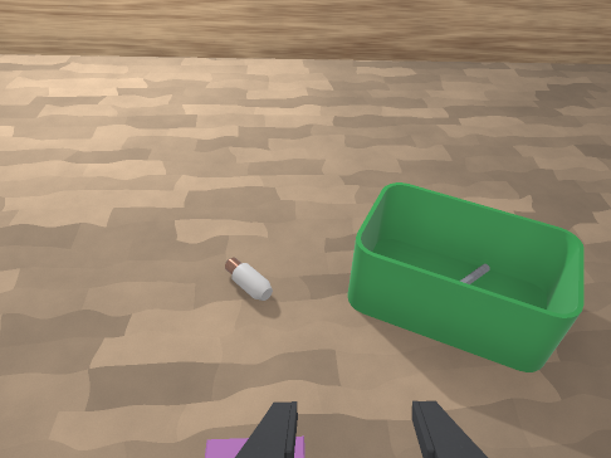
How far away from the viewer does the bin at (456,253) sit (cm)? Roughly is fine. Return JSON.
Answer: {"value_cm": 39}
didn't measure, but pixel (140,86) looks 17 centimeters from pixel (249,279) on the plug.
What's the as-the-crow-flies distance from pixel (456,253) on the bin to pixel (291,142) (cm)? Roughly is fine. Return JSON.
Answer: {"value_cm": 23}
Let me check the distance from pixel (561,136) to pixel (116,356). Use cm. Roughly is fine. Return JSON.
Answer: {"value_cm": 55}
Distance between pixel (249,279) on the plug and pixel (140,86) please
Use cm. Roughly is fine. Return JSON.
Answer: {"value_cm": 39}
